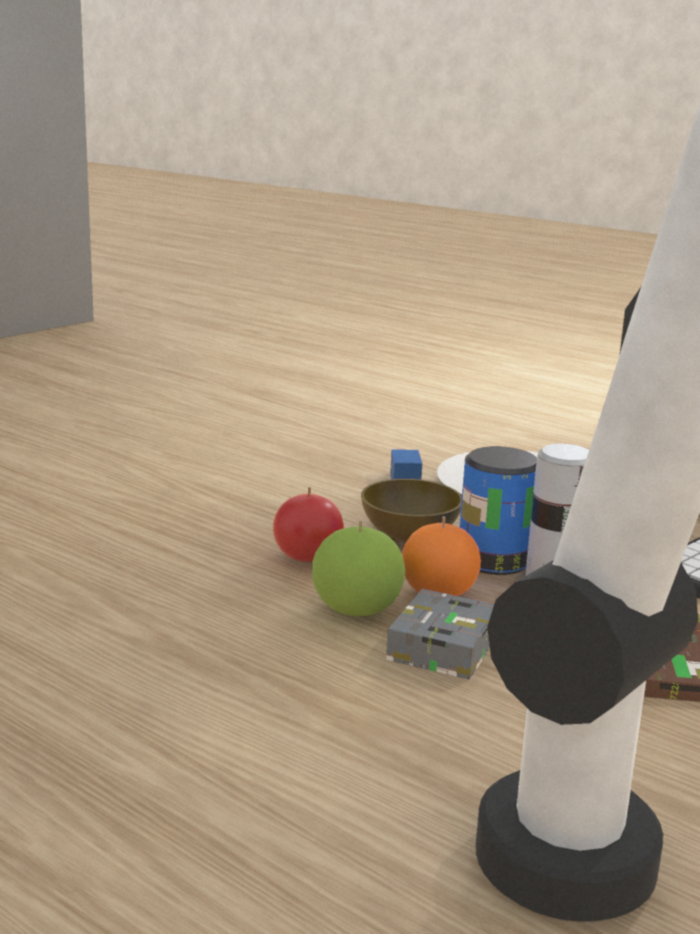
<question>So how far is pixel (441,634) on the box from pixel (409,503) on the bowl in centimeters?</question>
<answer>roughly 31.8cm</answer>
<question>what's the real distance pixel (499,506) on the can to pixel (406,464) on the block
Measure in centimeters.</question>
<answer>roughly 24.9cm</answer>
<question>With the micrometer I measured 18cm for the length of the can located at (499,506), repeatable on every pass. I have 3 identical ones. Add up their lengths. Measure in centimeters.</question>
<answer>54cm</answer>
